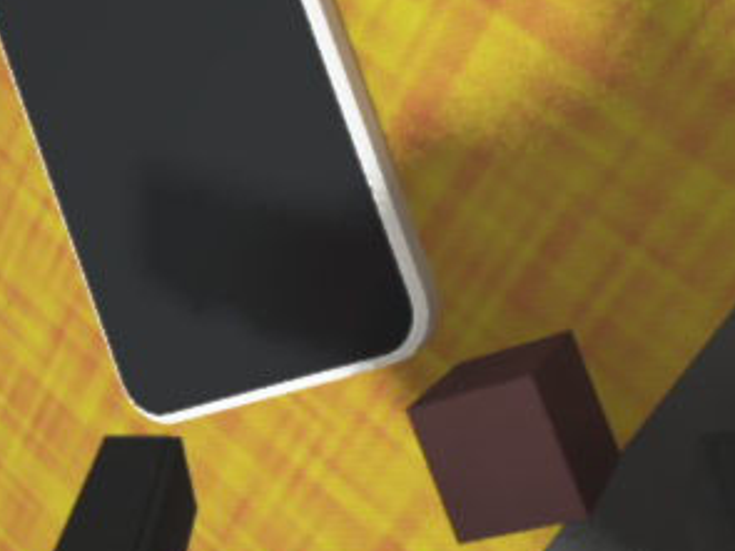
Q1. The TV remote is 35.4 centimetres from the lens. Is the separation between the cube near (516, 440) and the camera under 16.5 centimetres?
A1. Yep.

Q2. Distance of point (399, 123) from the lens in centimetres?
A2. 16.4

